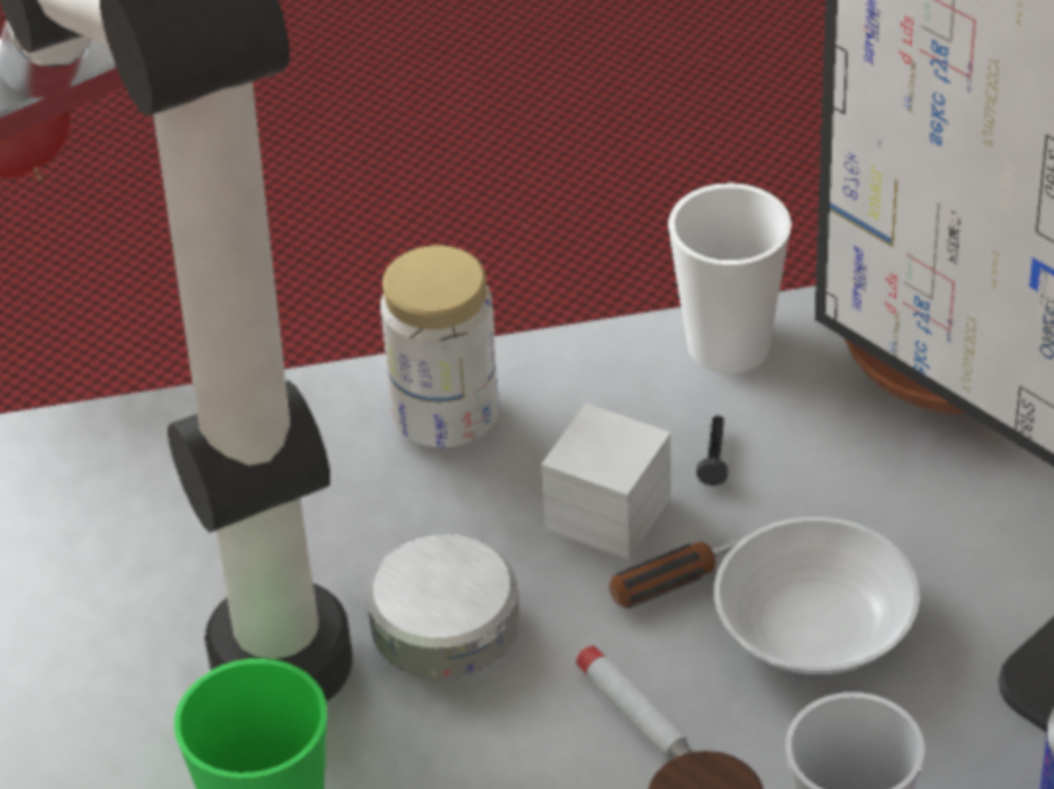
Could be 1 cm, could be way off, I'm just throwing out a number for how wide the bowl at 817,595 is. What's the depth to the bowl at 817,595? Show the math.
True size ≈ 11.5 cm
Edges: (714, 595), (918, 595)
Size in the image = 918 - 714 = 204 px
Focal length ≈ 2970 px
Depth = focal length · true size / size in the image = 2970 · 11.5 / 204 = 167.4 cm
